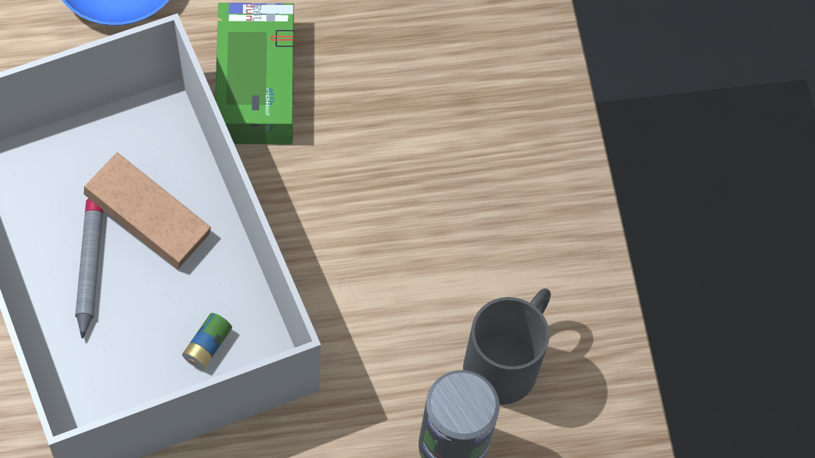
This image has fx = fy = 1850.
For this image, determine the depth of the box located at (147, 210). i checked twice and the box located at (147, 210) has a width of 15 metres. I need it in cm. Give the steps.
15 metres can't be right, so I'll go by the picture.
Actual size ≈ 5.5 cm
Endpoints: (130, 230), (163, 189)
Size in the image = sqrt((163 - 130)^2 + (230 - 189)^2) = 53 px
Depth = focal length * actual size / size in the image = 1850 * 5.5 / 53 = 192.0 cm
